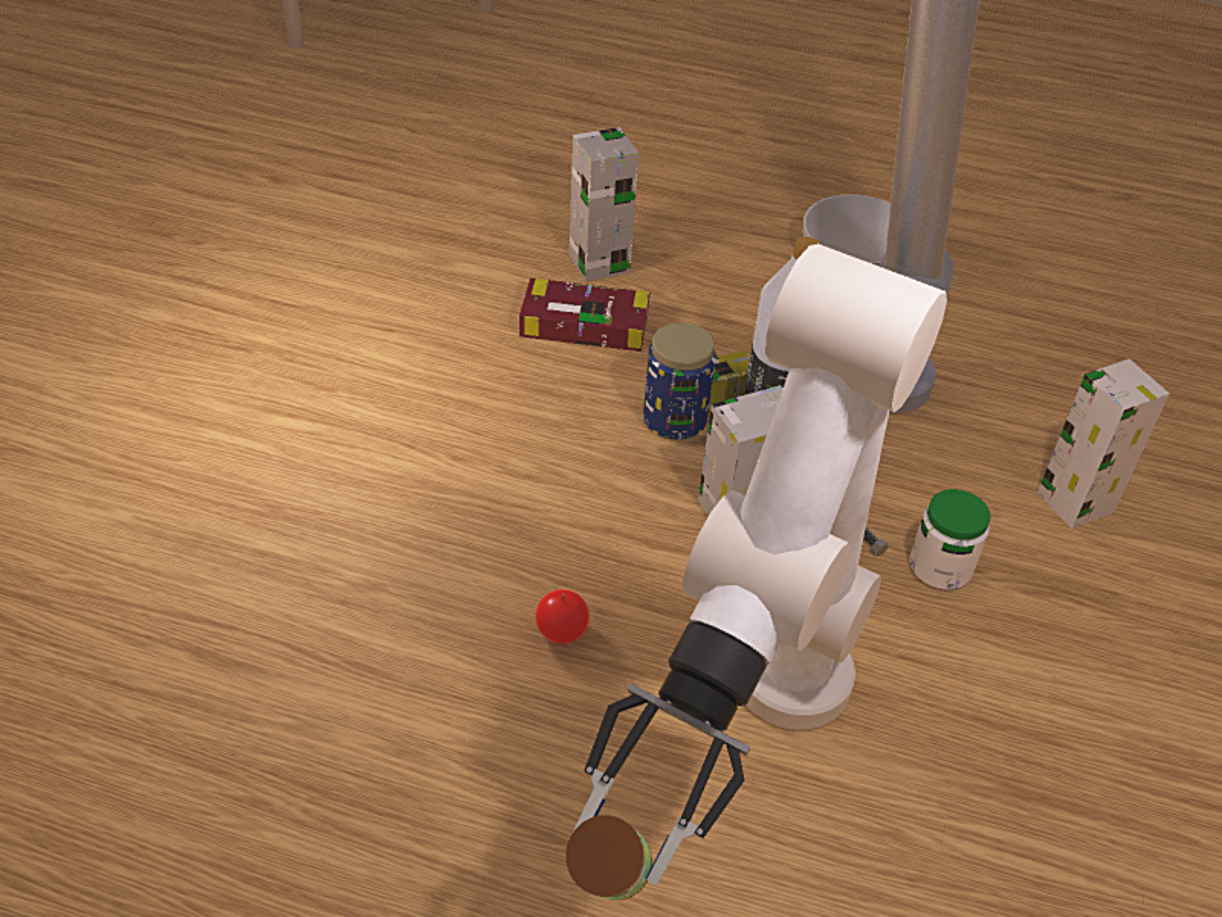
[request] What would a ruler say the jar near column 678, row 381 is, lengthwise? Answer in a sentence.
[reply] It's about 14.7cm long.
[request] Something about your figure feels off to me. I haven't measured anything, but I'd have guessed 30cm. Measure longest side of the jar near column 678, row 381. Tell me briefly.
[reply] Approximately 14.7cm.
